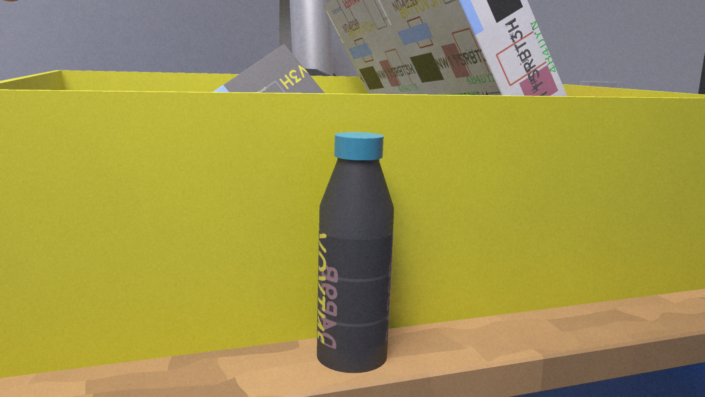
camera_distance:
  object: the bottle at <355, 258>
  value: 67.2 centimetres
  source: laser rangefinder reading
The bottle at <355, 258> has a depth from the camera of 67.2 centimetres.
